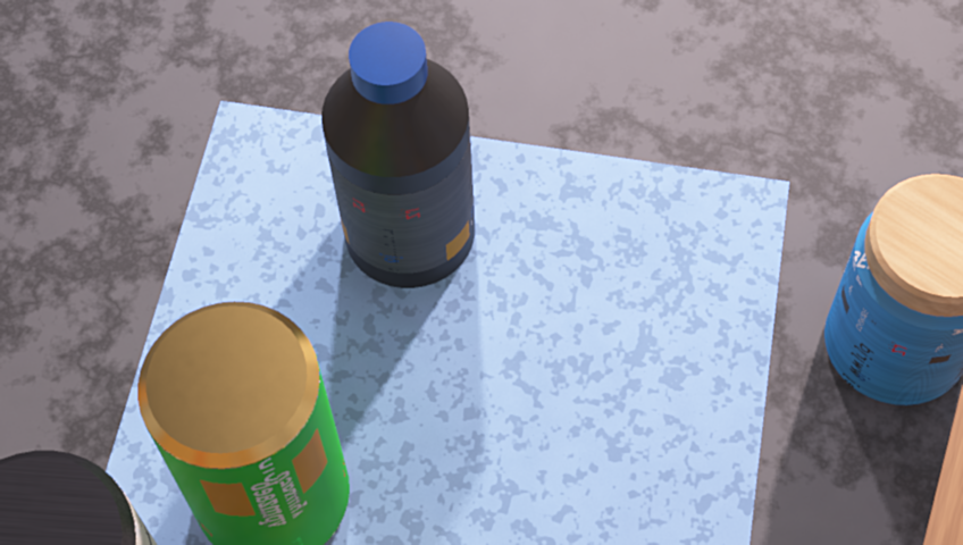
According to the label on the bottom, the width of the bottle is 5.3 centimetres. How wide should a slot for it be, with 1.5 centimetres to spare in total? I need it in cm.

6.8 centimetres

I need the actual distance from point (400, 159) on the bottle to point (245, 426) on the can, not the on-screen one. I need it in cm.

approx. 12.1 centimetres

